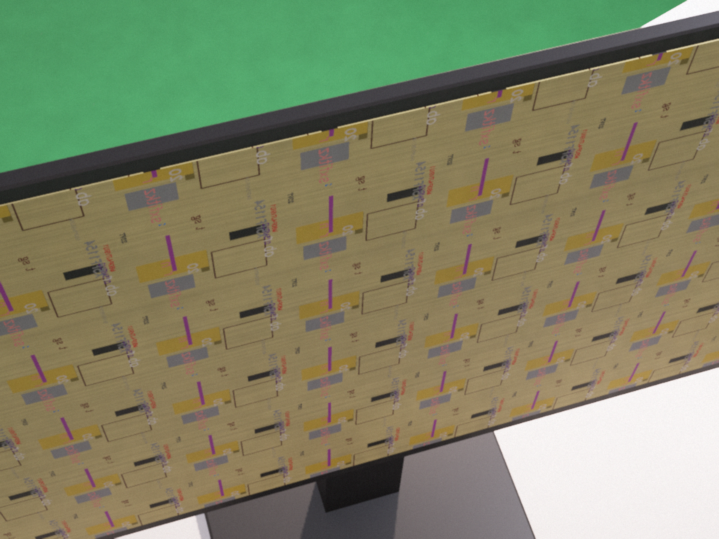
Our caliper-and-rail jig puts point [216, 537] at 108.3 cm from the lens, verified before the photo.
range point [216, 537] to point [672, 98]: 62.4 cm.
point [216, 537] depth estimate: 108.3 cm.
